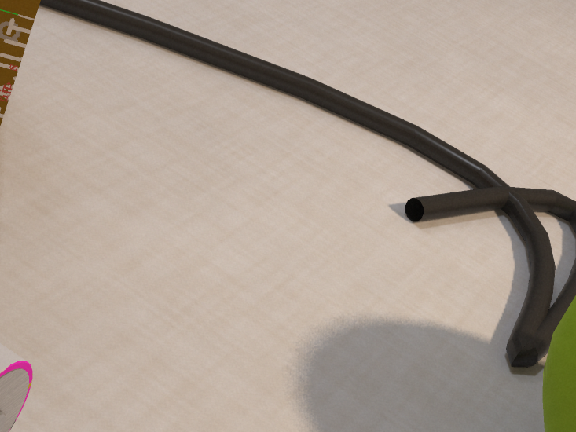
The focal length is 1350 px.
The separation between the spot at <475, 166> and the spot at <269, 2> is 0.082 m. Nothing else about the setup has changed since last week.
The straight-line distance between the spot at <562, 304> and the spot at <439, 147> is 0.057 m.
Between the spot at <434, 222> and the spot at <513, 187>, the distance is 0.028 m.
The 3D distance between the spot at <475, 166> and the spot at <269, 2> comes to 0.082 m.
